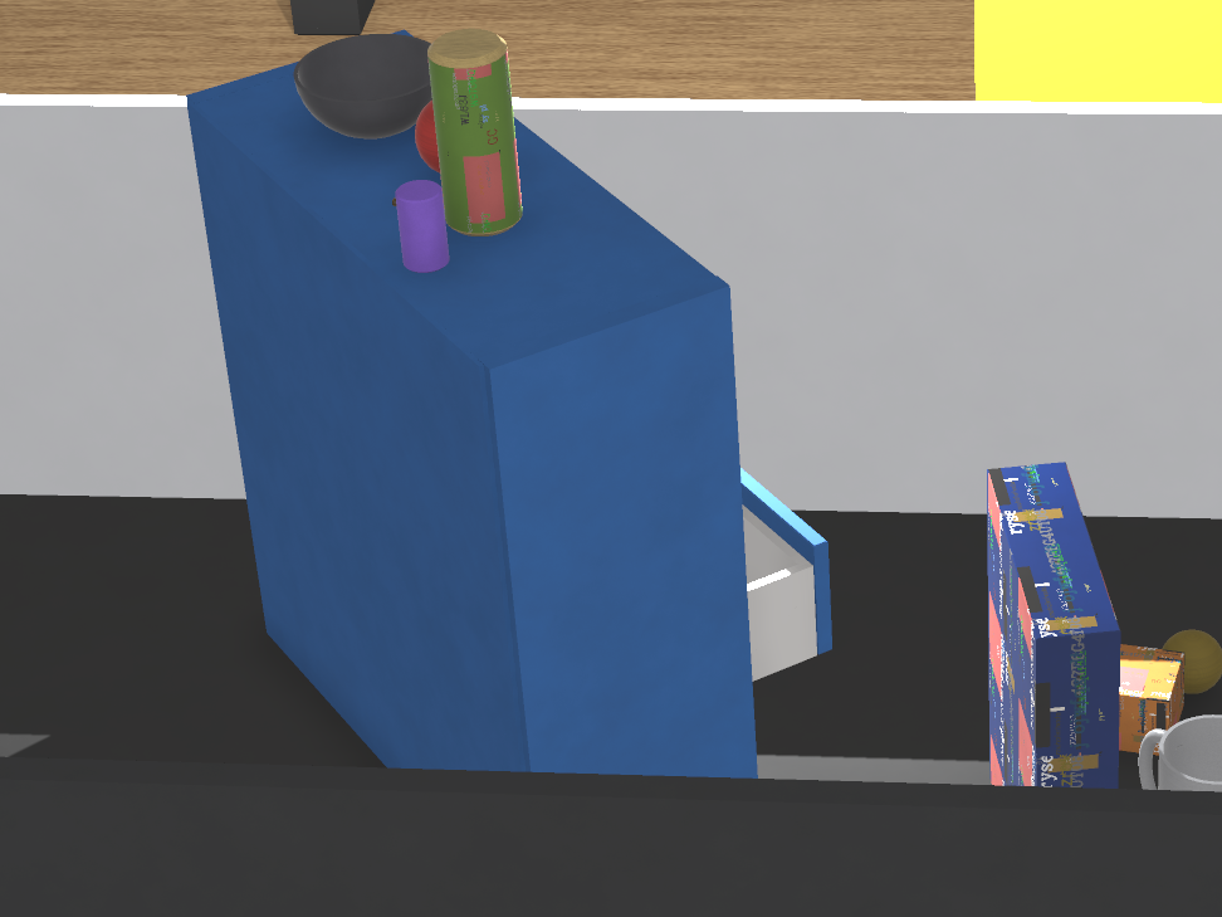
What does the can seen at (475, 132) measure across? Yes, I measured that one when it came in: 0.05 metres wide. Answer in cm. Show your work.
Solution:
Physical size = 5.0 cm (as stated)
No estimate is needed, so the answer is 5.0 cm.
